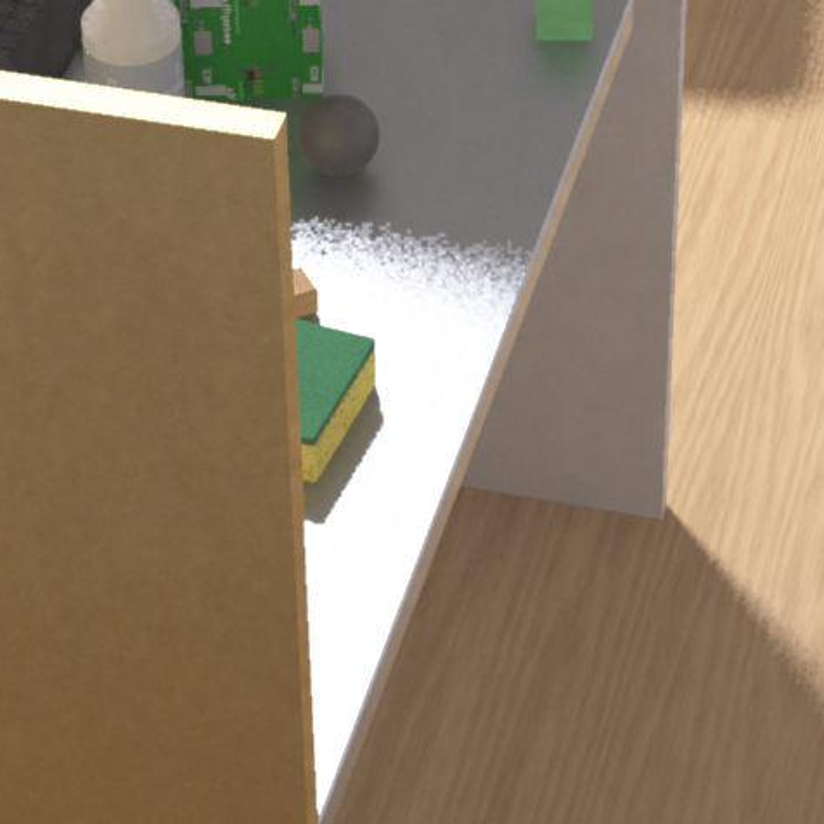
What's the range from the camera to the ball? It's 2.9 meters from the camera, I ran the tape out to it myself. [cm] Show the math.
Depth ≈ 290.0 cm (from the question)
So the depth is 290.0 cm.
